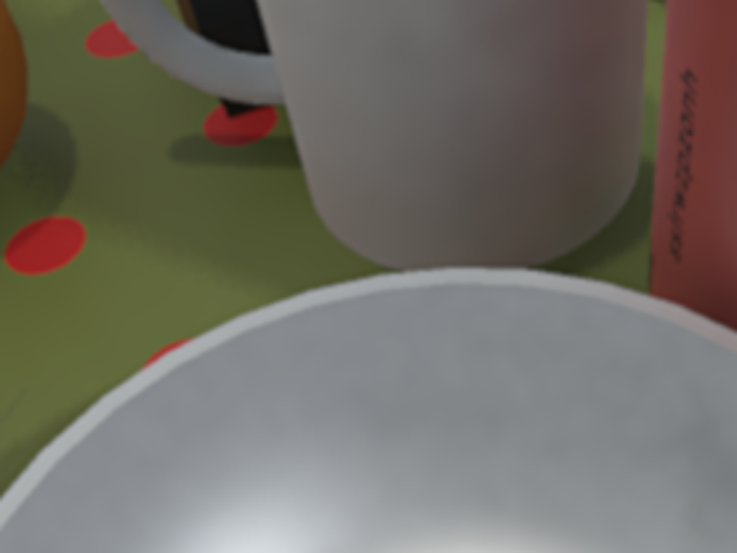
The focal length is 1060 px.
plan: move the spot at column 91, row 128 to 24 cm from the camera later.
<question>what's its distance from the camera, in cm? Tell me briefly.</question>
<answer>Close to 27 cm.</answer>
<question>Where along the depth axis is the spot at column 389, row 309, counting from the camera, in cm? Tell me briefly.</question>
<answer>Around 16 cm.</answer>
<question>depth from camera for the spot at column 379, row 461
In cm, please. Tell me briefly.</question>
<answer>Estimated at 17 cm.</answer>
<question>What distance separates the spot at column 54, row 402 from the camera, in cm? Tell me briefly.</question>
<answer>Roughly 21 cm from the viewpoint.</answer>
